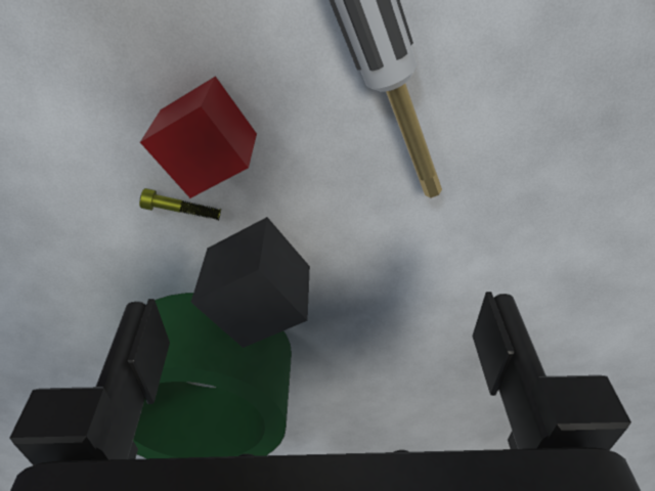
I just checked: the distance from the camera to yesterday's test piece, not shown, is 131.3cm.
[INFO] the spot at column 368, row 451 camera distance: 36.7cm
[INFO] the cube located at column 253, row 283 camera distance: 20.4cm
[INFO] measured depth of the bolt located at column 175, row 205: 21.4cm
